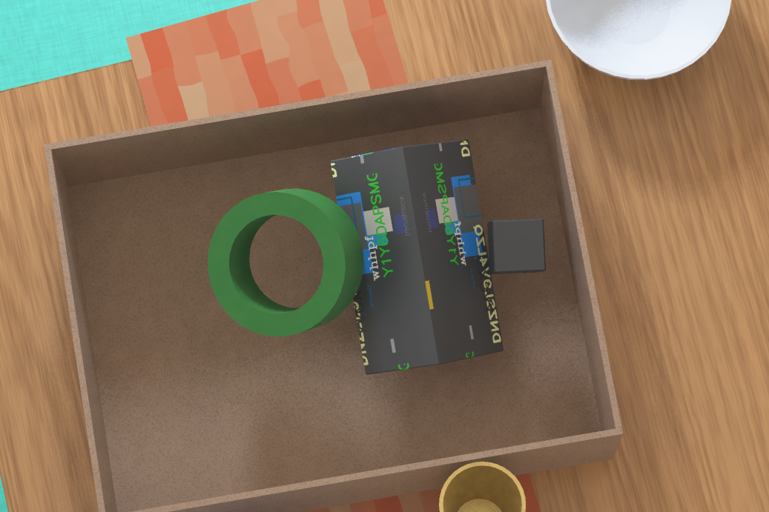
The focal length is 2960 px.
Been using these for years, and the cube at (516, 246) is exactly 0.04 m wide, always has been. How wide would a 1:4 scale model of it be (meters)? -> 0.01 m
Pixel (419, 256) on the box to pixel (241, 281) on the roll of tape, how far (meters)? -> 0.13 m
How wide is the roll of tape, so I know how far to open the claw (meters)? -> 0.11 m
